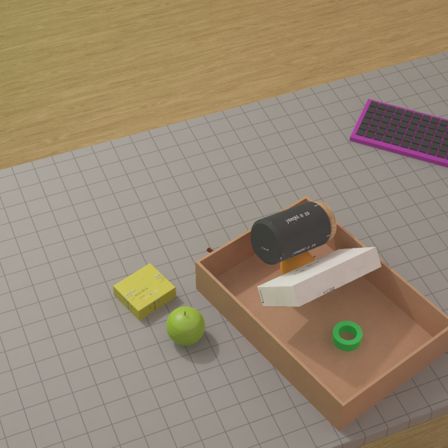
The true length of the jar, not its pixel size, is 0.16 m.
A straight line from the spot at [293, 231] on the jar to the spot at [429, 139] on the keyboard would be 0.5 m long.
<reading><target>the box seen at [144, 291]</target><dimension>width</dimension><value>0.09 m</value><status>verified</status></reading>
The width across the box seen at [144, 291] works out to 0.09 m.
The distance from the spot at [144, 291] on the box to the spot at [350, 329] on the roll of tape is 0.37 m.
